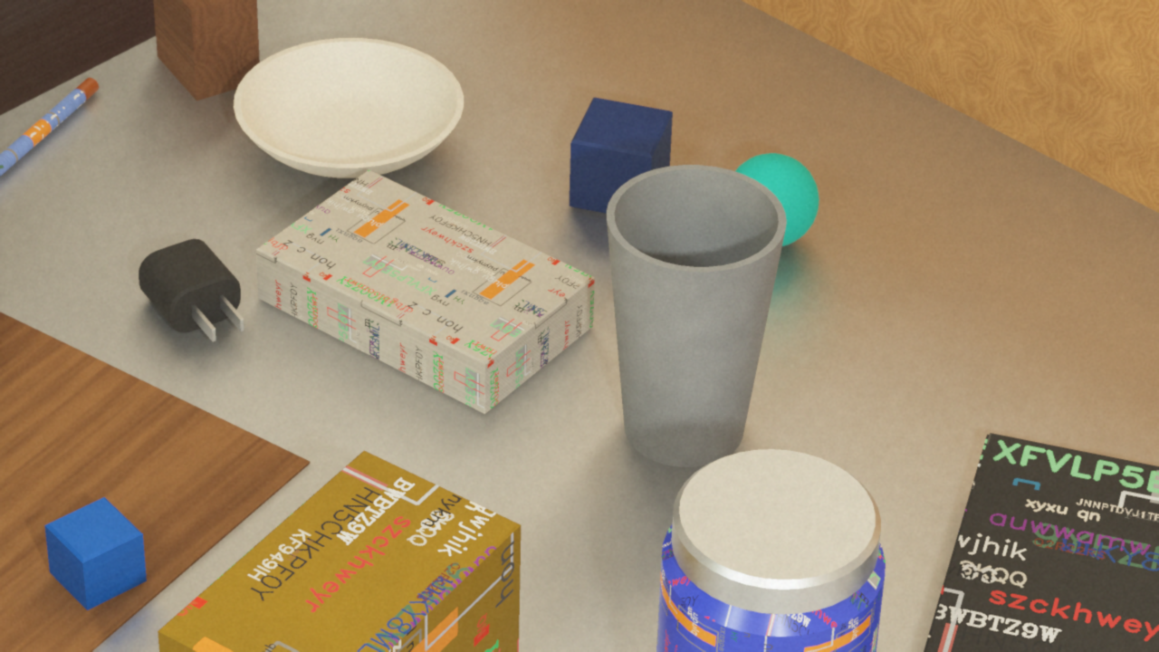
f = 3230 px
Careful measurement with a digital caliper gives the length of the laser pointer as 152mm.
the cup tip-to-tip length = 116mm.
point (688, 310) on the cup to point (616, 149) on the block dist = 180mm.
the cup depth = 1199mm.
